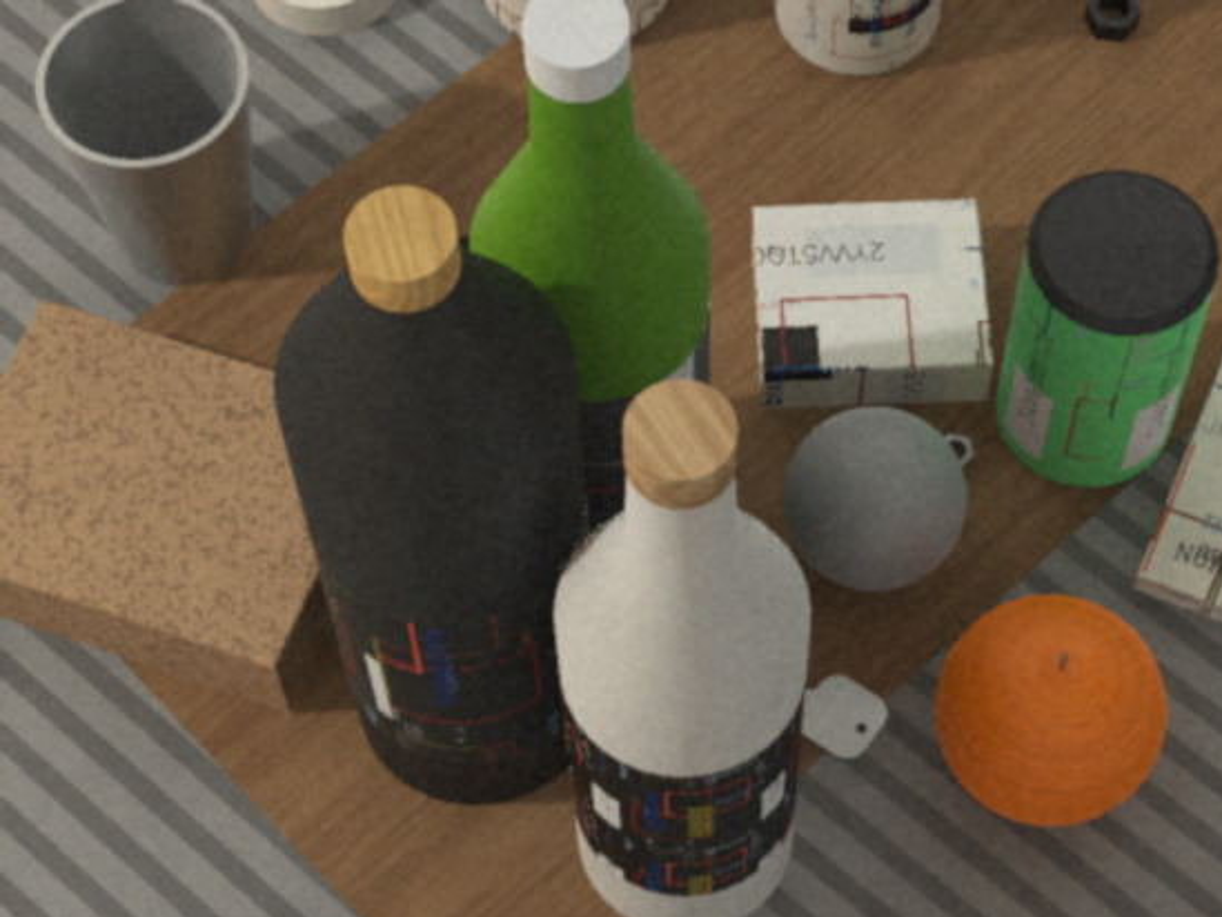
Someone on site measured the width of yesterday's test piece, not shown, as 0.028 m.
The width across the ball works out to 0.064 m.
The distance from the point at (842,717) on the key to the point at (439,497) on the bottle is 0.266 m.
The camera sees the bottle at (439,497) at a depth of 0.824 m.
